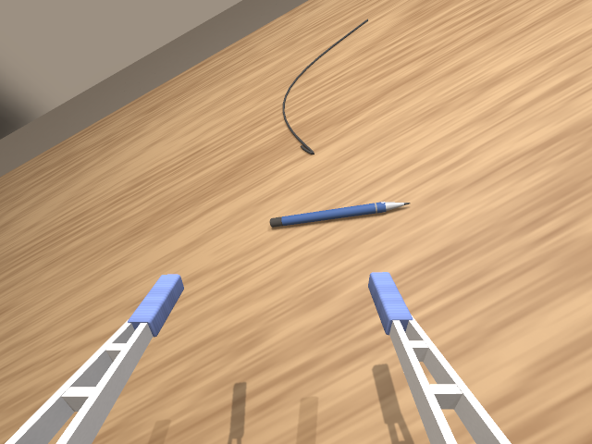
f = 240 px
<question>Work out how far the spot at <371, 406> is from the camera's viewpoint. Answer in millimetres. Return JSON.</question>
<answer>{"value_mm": 152}</answer>
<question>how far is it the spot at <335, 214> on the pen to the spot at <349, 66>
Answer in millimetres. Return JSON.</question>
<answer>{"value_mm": 264}</answer>
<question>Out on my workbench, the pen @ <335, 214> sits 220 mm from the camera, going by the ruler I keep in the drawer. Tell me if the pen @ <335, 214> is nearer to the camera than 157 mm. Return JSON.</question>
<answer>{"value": false}</answer>
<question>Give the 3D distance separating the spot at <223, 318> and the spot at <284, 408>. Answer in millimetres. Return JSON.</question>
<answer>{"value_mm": 83}</answer>
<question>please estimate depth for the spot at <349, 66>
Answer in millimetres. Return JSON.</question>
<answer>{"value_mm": 354}</answer>
